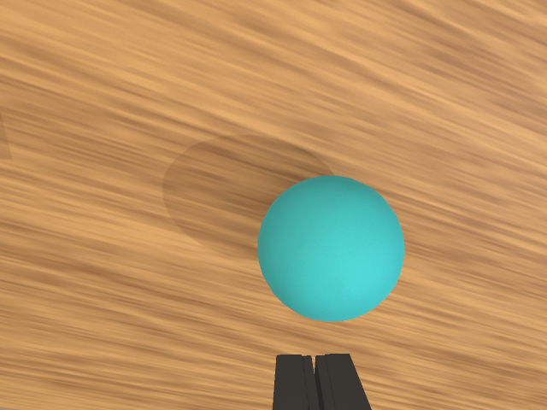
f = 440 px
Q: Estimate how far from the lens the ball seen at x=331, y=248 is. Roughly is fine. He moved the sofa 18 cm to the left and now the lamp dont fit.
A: 17 cm
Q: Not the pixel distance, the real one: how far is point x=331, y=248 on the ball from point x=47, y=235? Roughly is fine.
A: 15 cm
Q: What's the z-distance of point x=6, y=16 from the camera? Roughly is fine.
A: 18 cm
